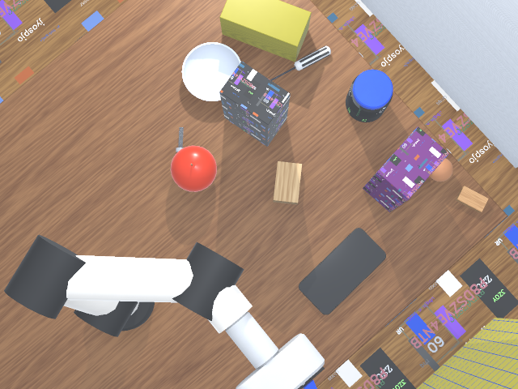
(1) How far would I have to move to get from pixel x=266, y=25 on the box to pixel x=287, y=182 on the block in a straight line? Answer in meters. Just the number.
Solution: 0.27
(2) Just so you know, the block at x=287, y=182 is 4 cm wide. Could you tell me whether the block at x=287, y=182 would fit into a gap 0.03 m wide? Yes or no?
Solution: no
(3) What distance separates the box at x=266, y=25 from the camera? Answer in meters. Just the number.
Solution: 1.25
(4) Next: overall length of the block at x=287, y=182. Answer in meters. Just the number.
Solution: 0.07
